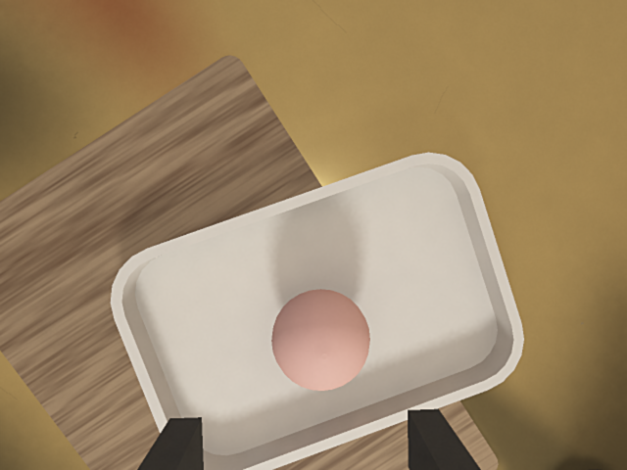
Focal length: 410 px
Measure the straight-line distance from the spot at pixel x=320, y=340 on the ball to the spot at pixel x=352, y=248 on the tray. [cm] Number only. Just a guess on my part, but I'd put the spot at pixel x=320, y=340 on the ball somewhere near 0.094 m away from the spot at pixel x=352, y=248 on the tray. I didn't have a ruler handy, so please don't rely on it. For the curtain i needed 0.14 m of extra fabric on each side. 8.6
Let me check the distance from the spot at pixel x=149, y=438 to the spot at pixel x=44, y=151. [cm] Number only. 22.9
